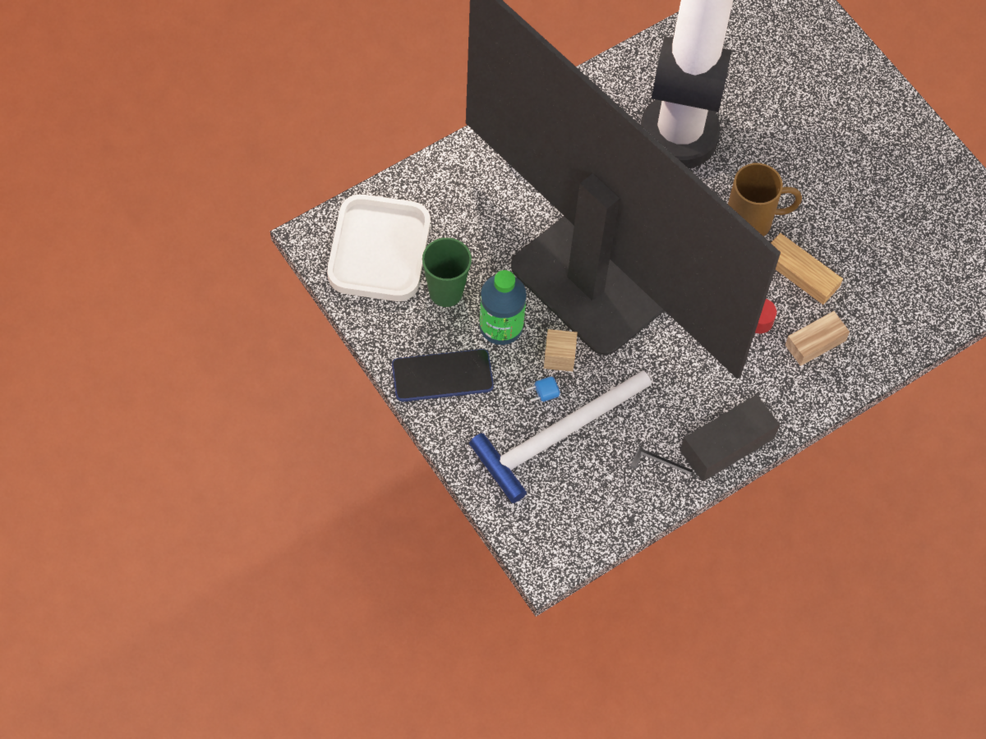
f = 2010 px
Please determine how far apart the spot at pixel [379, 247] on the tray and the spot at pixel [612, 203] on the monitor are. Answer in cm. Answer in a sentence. Taking depth into account, the spot at pixel [379, 247] on the tray and the spot at pixel [612, 203] on the monitor are 44 cm apart.
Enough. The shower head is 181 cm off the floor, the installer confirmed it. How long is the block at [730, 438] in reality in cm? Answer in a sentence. The overall length of the block at [730, 438] works out to 14 cm.
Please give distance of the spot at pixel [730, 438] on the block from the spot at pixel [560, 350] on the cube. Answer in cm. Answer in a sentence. The vector from the spot at pixel [730, 438] on the block to the spot at pixel [560, 350] on the cube has a length of 28 cm.
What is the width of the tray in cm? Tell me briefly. The true width of the tray is 14 cm.
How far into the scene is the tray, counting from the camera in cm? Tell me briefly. The depth of the tray is 307 cm.
